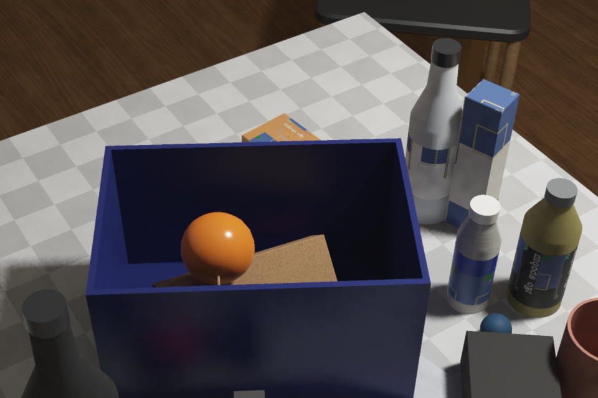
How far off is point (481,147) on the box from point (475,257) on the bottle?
13.2 cm.

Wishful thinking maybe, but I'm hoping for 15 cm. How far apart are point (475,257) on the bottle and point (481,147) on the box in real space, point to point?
13.2 cm.

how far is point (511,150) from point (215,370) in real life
53.4 cm.

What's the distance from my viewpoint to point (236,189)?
104.9 cm.

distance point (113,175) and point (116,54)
175.4 cm.

